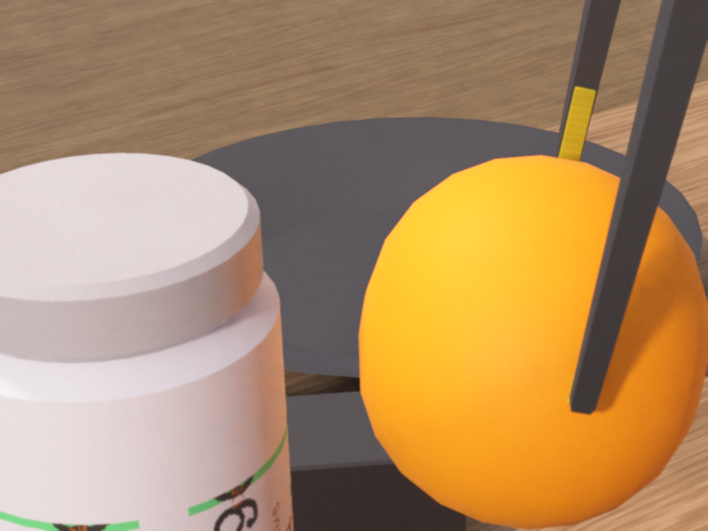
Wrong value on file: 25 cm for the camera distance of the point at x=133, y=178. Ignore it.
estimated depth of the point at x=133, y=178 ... 34 cm.
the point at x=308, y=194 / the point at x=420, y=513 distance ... 21 cm.
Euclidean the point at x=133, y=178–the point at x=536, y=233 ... 8 cm.
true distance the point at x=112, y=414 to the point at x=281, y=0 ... 347 cm.
